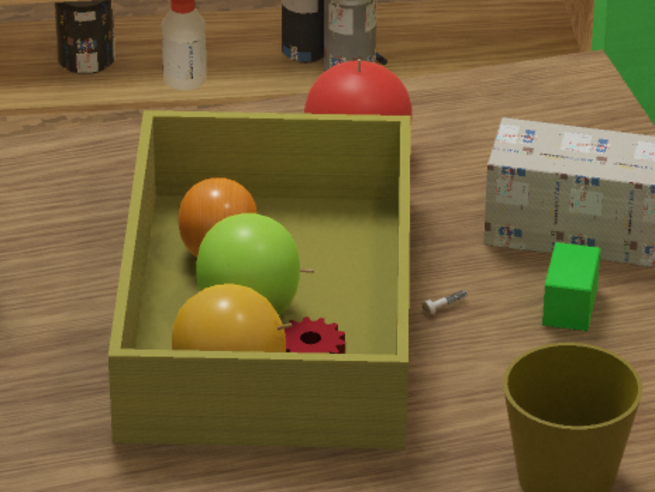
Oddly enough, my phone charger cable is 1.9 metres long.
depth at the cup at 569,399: 1.97 metres
